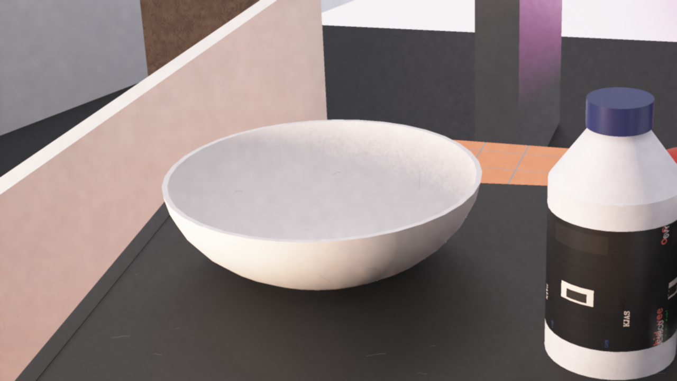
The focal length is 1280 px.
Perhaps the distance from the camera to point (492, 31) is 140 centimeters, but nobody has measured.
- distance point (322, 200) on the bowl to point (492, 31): 270 centimeters
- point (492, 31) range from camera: 341 centimeters
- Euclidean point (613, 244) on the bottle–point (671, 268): 3.4 centimeters
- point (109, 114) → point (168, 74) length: 12.1 centimeters
